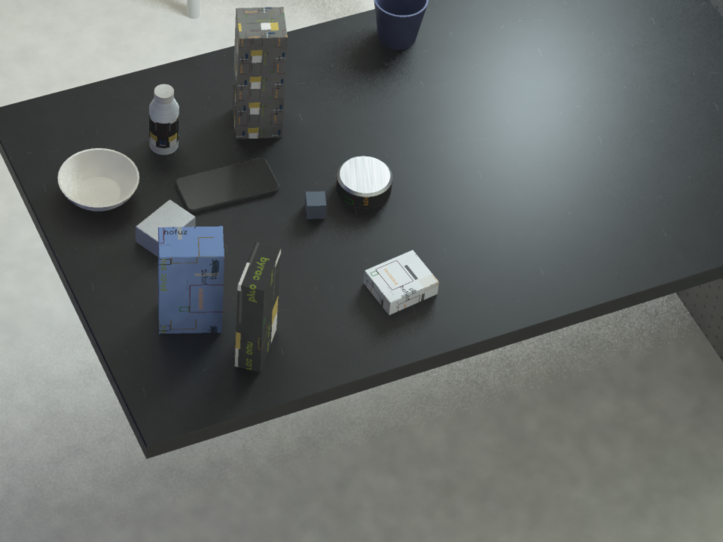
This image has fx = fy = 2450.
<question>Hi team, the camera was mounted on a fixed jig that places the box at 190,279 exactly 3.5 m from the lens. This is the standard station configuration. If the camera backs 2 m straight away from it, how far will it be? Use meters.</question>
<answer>It works out to 5.5 m.</answer>
